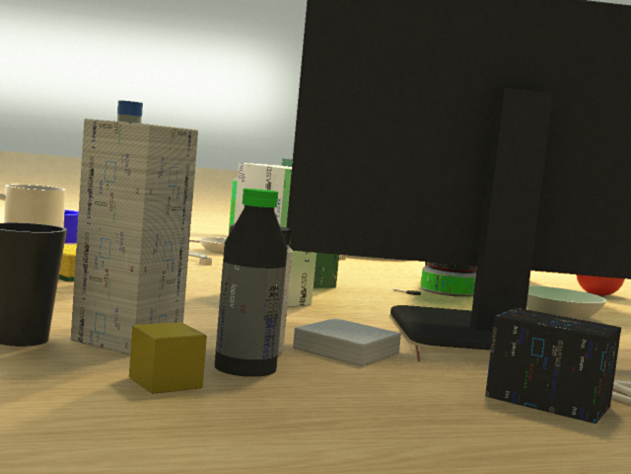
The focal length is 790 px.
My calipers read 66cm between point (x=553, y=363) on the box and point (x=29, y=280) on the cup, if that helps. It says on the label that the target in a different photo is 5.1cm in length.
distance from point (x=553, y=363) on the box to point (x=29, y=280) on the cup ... 66cm
